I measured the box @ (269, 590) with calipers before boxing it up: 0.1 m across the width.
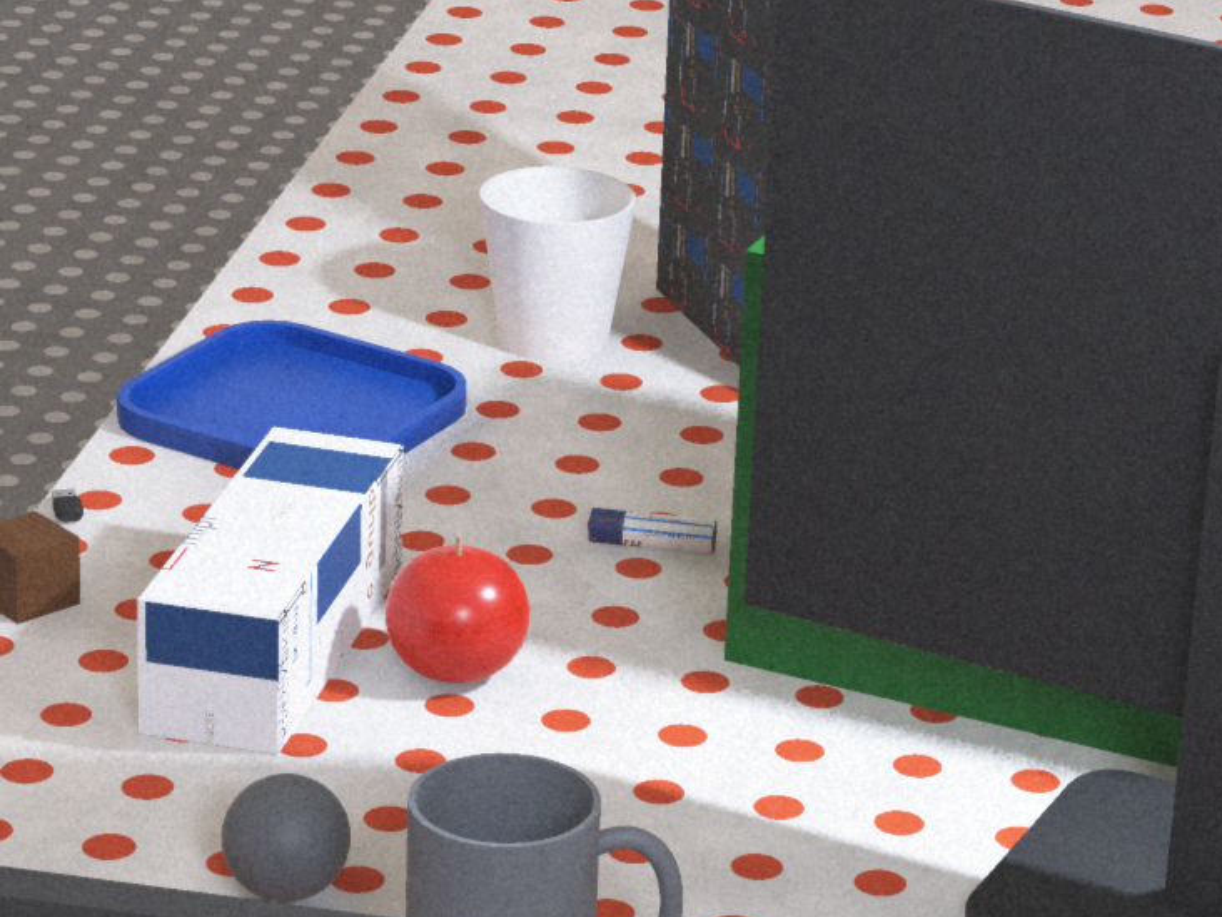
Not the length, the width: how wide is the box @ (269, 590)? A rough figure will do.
0.1 m.
